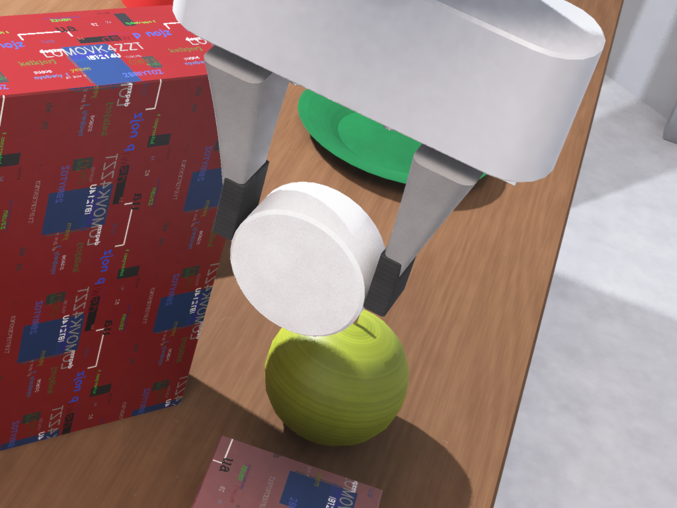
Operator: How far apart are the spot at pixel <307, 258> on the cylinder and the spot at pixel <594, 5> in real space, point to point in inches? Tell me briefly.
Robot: Looks like 38.3 inches.
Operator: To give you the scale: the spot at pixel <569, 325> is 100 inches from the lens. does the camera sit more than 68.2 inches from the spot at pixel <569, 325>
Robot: yes
